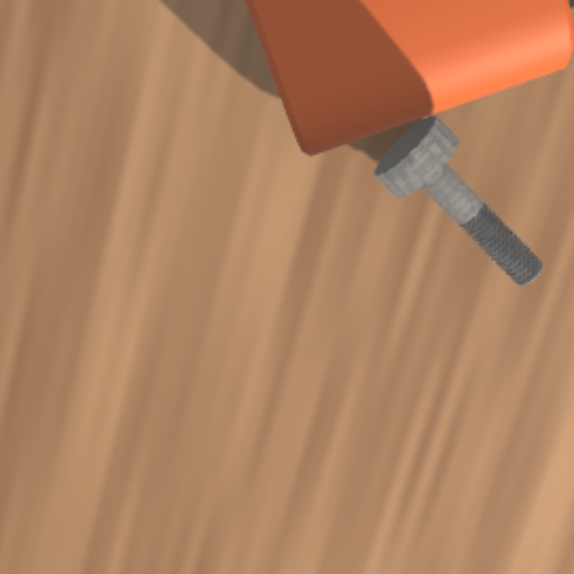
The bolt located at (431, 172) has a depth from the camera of 10.3 centimeters.
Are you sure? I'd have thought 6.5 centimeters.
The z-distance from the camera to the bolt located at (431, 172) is 10.3 centimeters.
